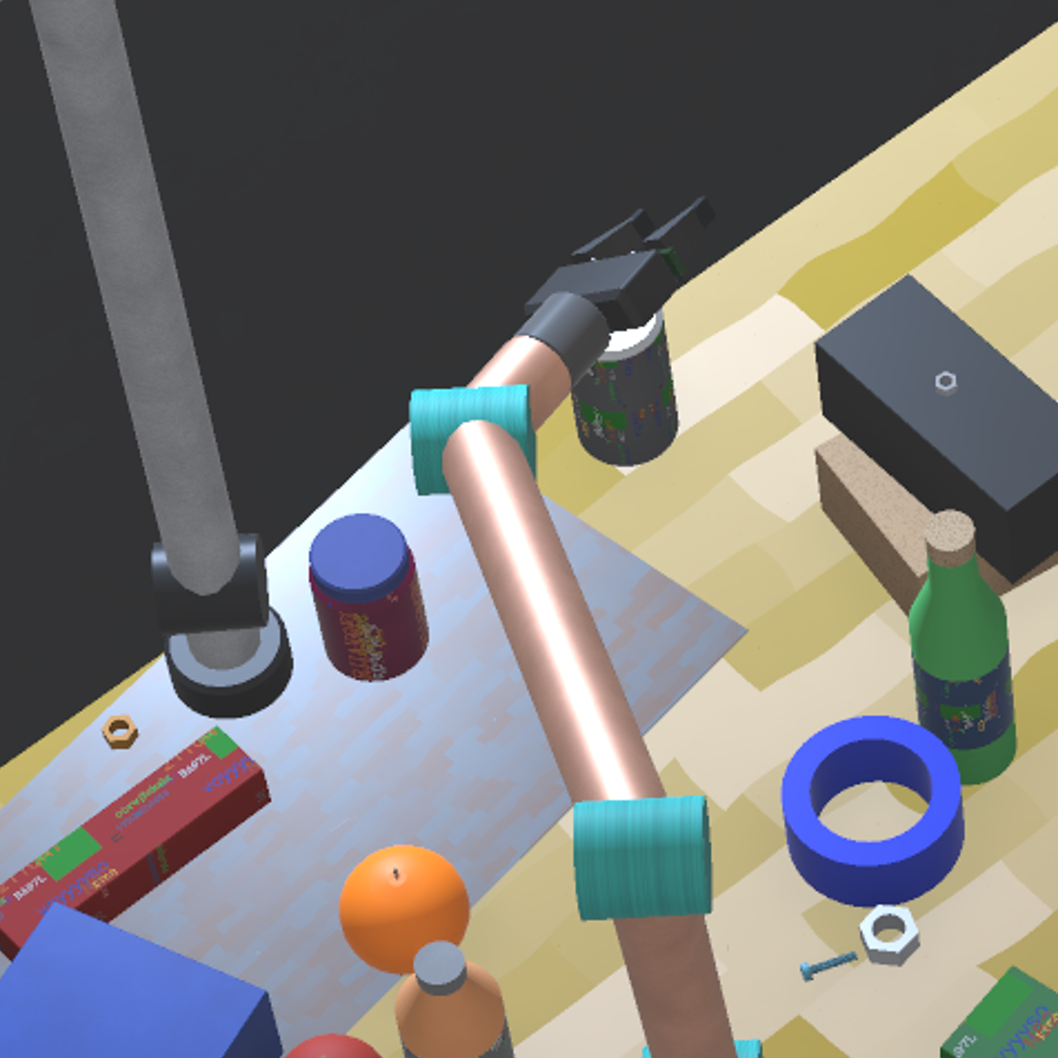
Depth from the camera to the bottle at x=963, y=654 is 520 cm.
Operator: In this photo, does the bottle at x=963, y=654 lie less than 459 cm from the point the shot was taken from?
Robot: no
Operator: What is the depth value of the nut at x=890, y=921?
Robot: 526 cm
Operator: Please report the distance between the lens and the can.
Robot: 547 cm
